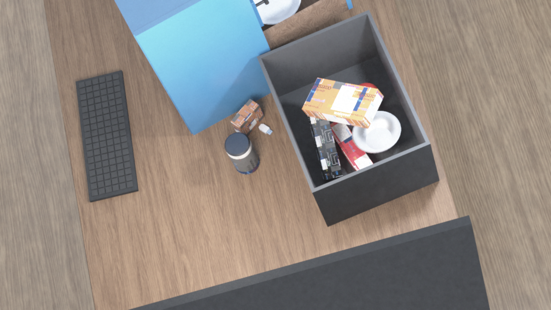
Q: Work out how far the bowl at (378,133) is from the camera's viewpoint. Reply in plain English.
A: I'd estimate 3.71 metres.
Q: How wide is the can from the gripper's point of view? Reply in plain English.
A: 0.06 metres
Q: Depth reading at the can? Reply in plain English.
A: That's 3.66 metres.
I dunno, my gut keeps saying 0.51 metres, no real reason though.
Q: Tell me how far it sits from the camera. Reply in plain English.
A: Roughly 3.66 metres from the viewpoint.
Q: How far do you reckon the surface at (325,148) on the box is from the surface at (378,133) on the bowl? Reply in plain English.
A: 0.15 metres or so.
